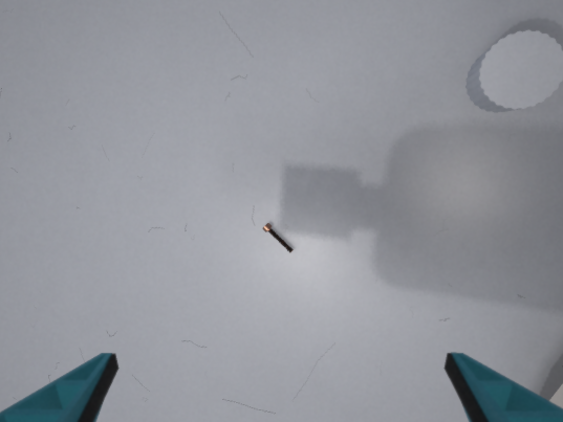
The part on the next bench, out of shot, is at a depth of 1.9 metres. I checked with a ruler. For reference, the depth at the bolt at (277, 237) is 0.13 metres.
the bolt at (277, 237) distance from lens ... 0.13 metres.
